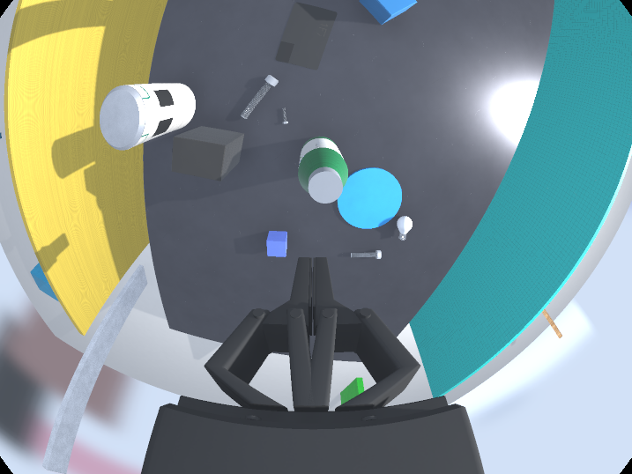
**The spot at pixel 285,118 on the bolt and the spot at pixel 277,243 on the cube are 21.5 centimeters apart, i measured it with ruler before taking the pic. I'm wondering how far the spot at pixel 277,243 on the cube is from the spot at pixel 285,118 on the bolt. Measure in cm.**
21.5 centimeters.

